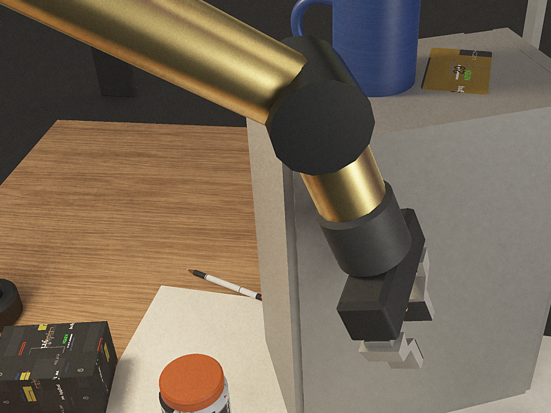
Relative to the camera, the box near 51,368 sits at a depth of 73 centimetres.
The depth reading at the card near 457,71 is 59 centimetres.
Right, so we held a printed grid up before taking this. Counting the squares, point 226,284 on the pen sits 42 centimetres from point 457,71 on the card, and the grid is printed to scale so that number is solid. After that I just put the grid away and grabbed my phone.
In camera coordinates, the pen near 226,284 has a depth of 86 centimetres.
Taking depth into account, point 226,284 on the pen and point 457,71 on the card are 42 centimetres apart.
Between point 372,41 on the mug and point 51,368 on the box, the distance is 45 centimetres.
